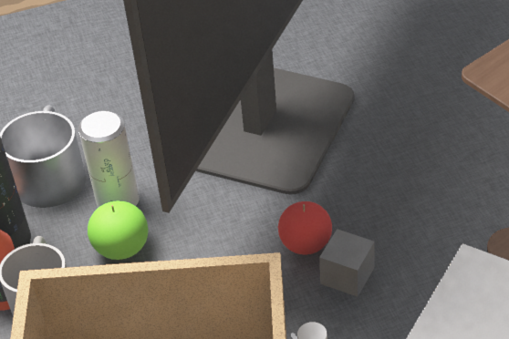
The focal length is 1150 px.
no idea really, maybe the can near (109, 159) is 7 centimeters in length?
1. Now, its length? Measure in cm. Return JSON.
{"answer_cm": 11}
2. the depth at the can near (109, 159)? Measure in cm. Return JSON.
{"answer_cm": 136}
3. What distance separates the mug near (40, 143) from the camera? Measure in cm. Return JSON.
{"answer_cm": 148}
